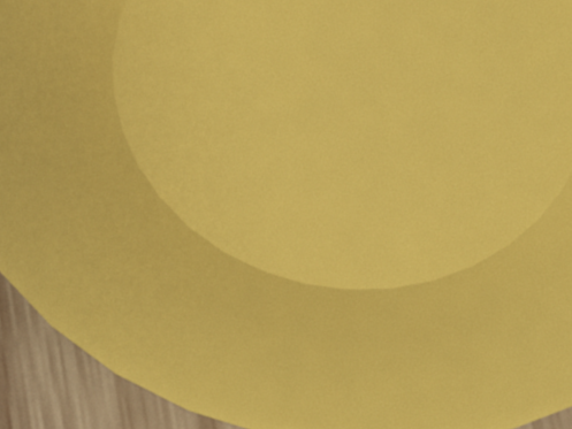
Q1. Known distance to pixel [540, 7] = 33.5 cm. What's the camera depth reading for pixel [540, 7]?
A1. It's 33.5 cm away.

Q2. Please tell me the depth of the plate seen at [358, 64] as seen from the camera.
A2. Depth: 32.9 cm.

